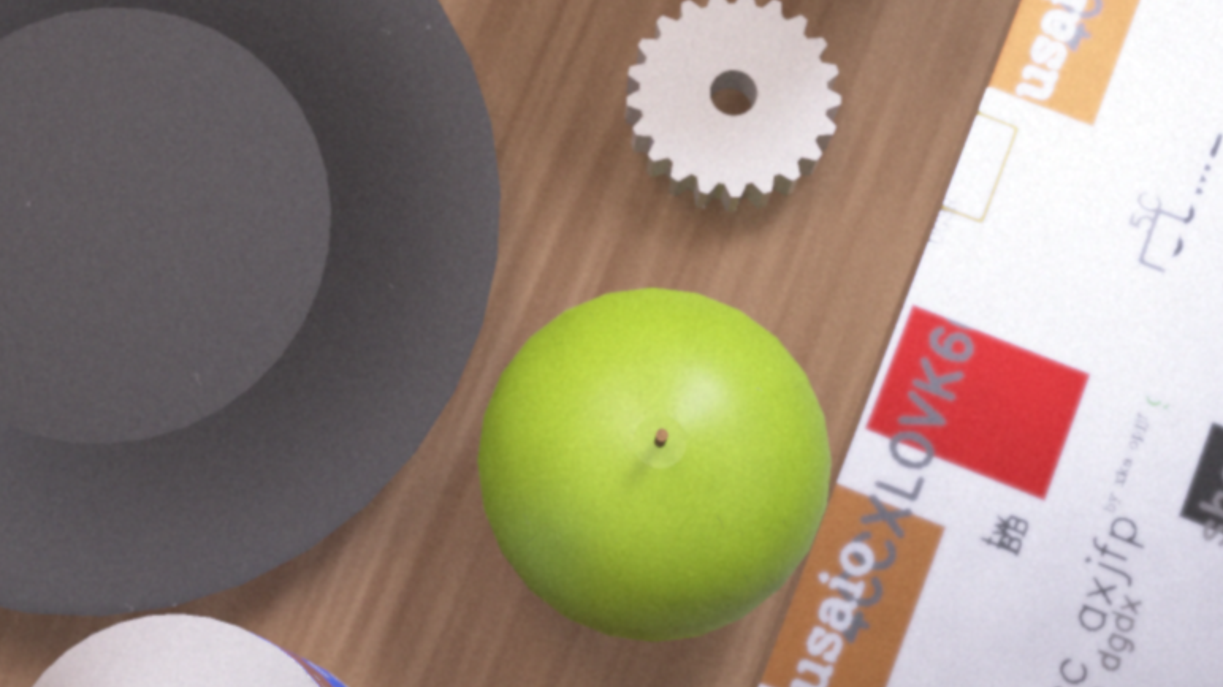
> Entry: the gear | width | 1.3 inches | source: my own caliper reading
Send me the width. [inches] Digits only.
1.3
